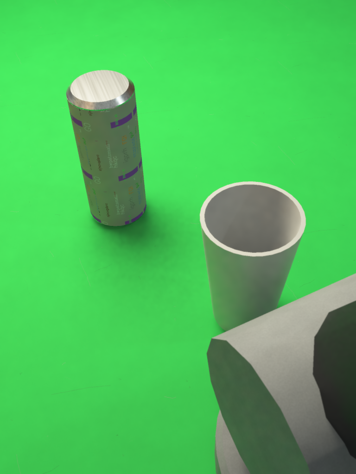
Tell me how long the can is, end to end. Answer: 138 millimetres.
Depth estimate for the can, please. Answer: 432 millimetres.
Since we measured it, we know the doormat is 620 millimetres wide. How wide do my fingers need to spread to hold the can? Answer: 51 millimetres.
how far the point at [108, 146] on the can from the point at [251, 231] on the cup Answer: 131 millimetres.
